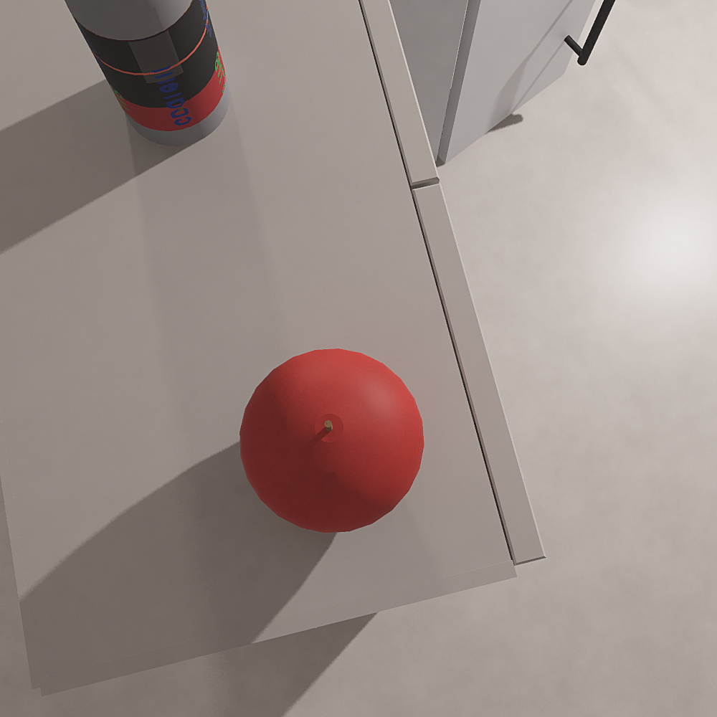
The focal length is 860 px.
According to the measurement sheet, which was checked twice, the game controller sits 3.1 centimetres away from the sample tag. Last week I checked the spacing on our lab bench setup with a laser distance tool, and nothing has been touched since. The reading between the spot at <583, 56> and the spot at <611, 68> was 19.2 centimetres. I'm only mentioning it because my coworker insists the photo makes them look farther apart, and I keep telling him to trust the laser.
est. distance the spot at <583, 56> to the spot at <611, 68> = 19.2 centimetres.
